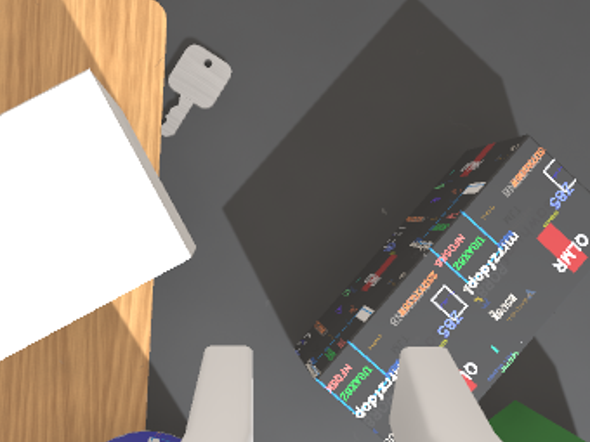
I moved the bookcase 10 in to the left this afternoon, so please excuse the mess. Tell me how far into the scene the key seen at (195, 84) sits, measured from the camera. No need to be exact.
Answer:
11 in
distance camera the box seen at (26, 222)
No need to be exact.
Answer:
8 in
